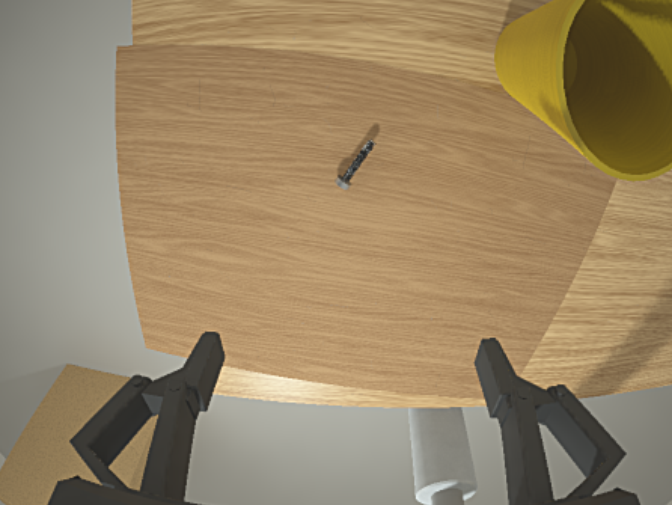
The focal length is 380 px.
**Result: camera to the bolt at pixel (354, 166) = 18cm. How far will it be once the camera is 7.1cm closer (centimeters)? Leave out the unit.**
10.9

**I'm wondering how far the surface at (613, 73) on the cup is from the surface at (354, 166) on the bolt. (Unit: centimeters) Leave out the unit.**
13.1

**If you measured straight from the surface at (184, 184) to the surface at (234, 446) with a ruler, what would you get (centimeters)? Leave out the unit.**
162

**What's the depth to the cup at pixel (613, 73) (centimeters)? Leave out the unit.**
12.1

